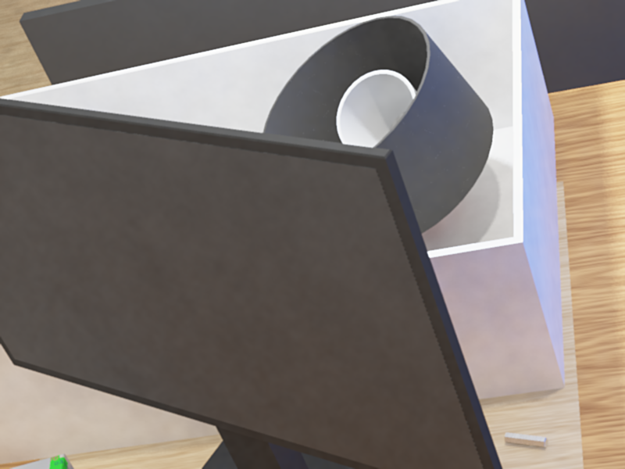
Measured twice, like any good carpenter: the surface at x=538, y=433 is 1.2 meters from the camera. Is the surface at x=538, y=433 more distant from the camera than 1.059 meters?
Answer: Yes
